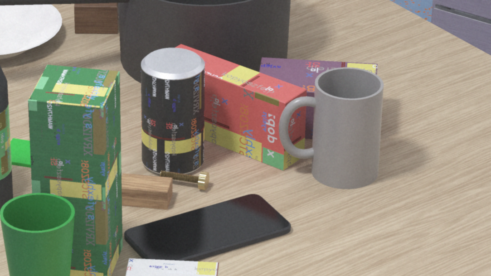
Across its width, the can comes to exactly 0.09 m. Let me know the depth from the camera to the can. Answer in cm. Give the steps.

Real span ≈ 9.0 cm (as stated)
Edge pixels: (141, 111), (204, 111)
Span in the image = 204 - 141 = 63 px
Focal length ≈ 1990 px
Distance from the camera = focal length * real span / span in the image = 1990 * 9.0 / 63 = 284.3 cm
